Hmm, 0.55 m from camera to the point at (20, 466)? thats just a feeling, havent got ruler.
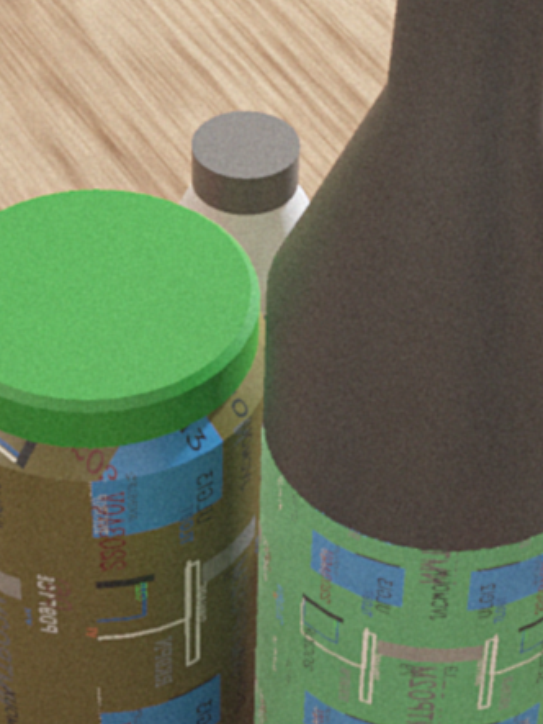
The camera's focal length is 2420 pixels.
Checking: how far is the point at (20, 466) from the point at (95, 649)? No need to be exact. ~0.06 m
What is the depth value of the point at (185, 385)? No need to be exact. I'd estimate 0.53 m.
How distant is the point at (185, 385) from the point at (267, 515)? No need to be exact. roughly 0.03 m
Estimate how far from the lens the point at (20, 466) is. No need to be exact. Maybe 0.54 m.
